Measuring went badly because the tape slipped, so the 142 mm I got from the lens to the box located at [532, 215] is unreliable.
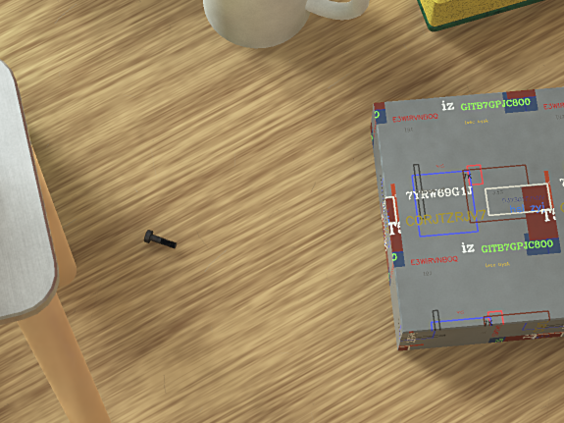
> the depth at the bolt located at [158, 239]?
The depth is 875 mm.
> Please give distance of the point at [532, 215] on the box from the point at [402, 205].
Around 71 mm, point to point.
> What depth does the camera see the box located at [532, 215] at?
About 850 mm.
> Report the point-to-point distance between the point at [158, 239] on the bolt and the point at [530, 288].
Around 209 mm.
